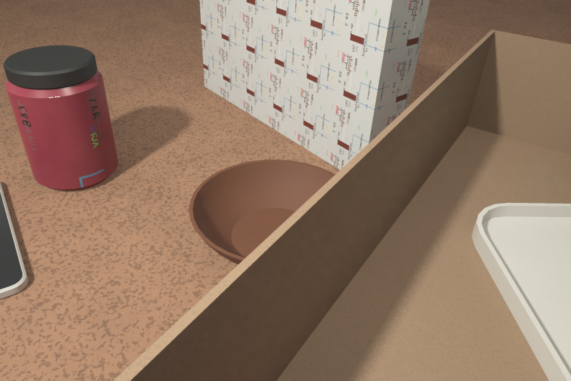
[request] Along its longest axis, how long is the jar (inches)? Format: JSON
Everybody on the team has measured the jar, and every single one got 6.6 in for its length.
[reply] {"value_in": 6.6}
